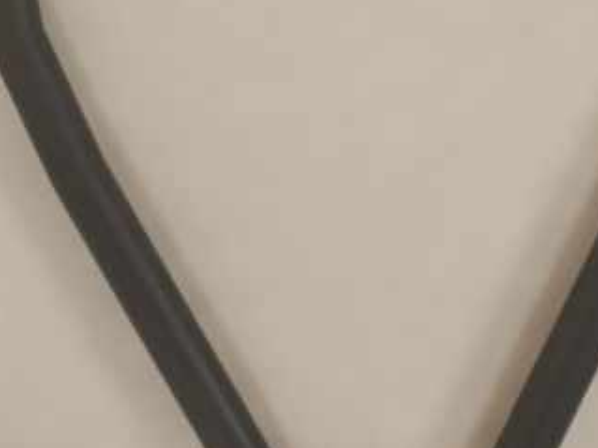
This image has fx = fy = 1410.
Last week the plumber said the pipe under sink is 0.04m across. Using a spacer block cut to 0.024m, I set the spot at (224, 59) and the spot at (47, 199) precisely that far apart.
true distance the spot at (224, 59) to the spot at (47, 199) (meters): 0.024
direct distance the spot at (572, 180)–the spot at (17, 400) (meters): 0.064
